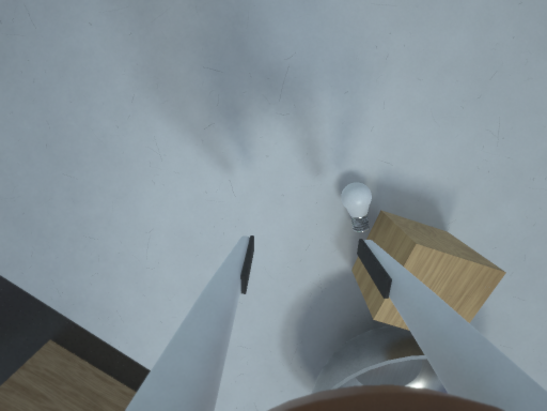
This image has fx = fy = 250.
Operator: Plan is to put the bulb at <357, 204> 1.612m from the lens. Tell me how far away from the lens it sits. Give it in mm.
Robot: Around 172 millimeters.
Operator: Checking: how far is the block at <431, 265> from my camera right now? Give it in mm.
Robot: Around 145 millimeters.
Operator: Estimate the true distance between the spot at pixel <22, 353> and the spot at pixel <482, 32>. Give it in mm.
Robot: Around 2159 millimeters.
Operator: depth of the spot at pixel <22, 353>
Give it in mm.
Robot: Around 1401 millimeters.
